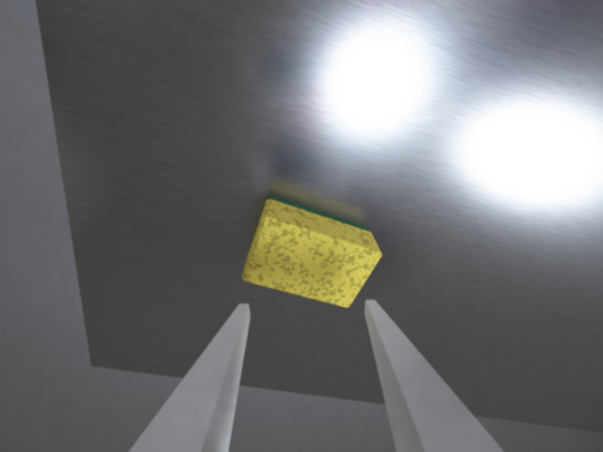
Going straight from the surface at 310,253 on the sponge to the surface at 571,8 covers 0.206 m.
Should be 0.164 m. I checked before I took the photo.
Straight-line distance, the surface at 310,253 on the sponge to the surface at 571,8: 0.164 m.
